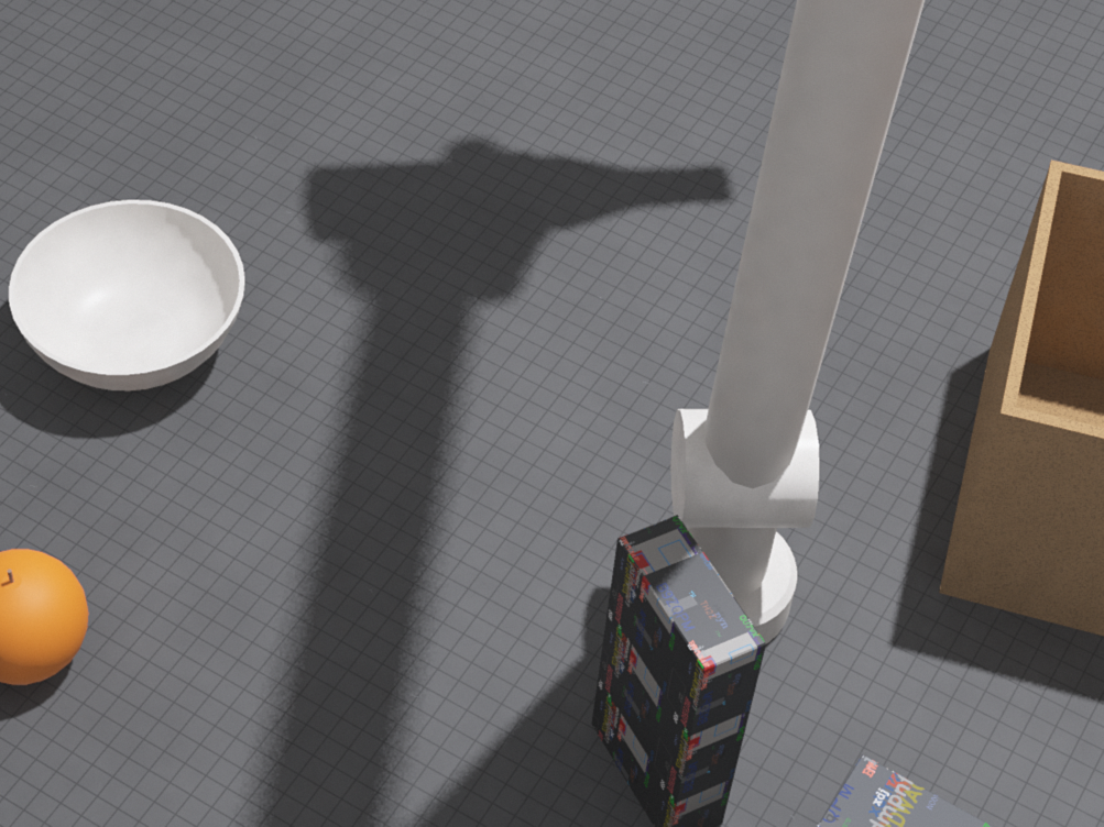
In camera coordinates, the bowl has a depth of 145.5 cm.
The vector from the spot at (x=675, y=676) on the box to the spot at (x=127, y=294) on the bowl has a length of 51.1 cm.
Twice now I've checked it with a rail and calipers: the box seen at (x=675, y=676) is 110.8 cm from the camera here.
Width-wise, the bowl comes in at 14.6 cm.
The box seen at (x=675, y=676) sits 110.8 cm from the camera.
